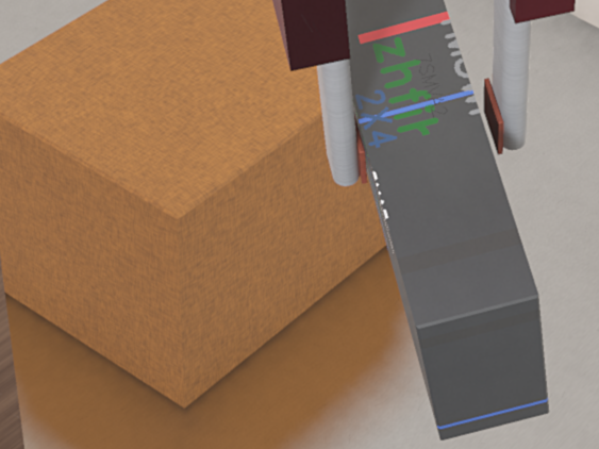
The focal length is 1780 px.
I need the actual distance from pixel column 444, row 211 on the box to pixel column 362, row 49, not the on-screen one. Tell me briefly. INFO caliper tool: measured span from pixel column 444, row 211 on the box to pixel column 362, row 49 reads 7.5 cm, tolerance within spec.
Straight line: 7.5 cm.
